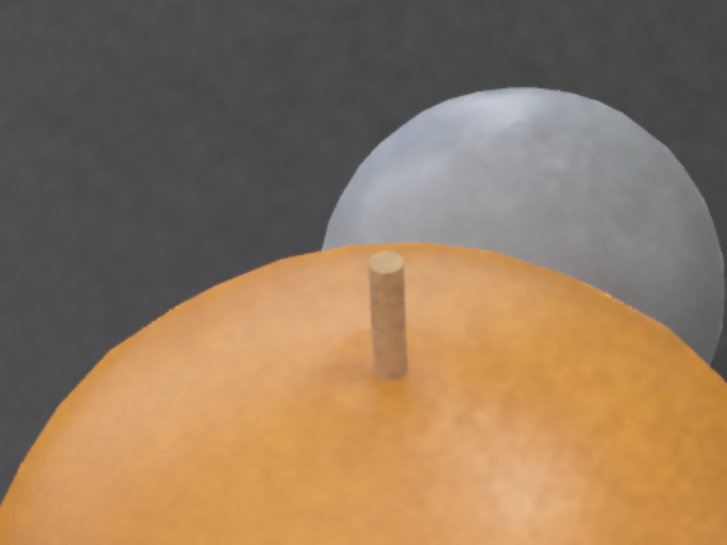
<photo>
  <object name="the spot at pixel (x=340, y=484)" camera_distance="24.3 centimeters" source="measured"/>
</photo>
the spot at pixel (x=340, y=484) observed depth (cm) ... 24.3
